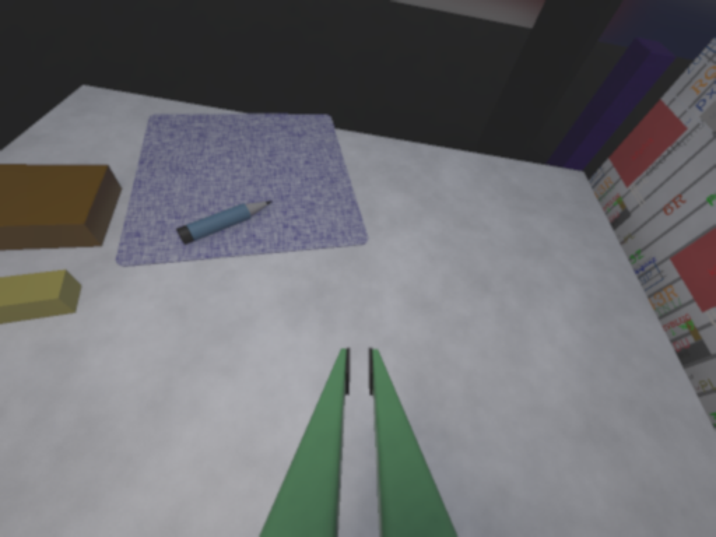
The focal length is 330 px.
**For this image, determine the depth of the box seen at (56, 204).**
30.2 cm

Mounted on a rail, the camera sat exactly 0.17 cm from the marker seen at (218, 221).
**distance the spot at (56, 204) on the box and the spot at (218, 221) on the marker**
14 cm

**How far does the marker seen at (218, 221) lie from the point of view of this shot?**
0.17 cm can't be right. It looks like about 33.6 cm.

